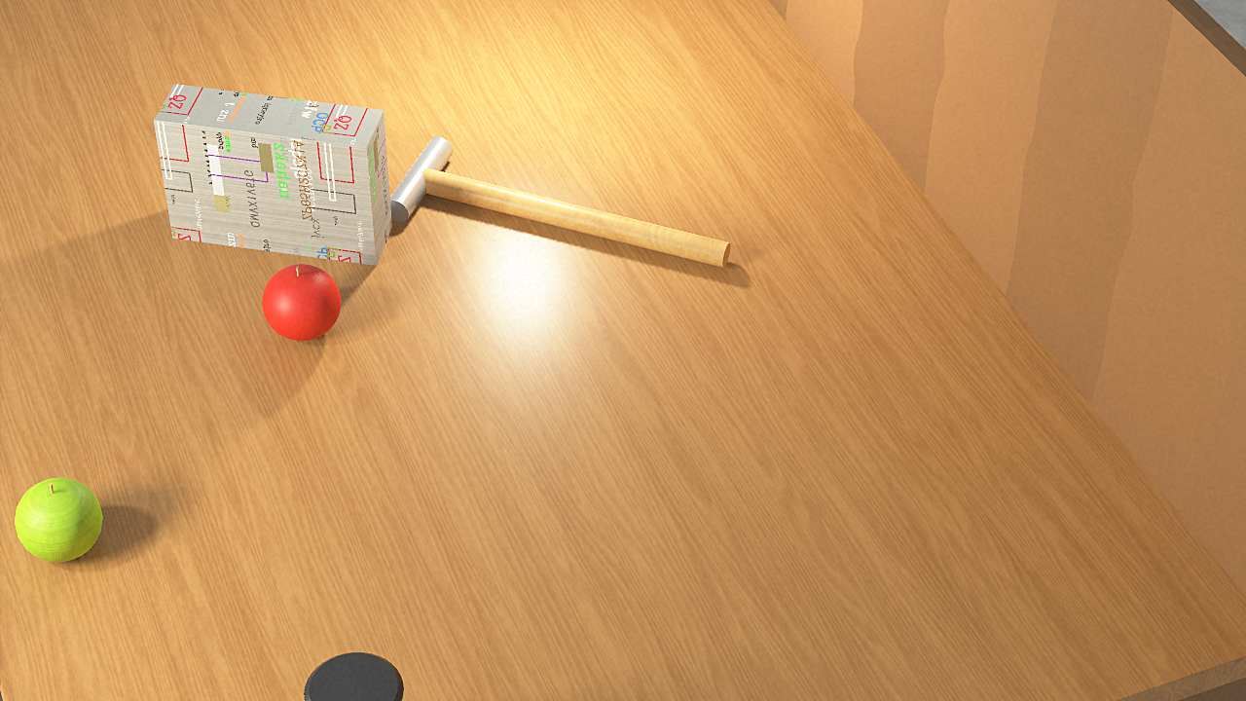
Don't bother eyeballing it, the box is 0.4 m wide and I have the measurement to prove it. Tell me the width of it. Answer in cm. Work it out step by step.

Real size = 40.0 cm (as stated)
So the width is 40.0 cm.
